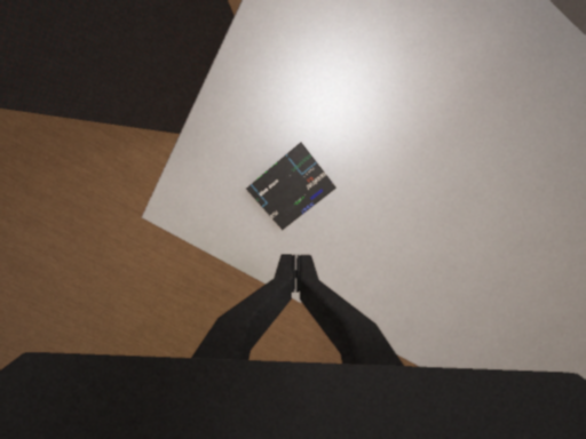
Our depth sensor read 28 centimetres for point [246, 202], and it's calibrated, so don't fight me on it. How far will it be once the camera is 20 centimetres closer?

8 centimetres

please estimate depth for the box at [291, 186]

25 centimetres

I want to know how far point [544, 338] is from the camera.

34.2 centimetres

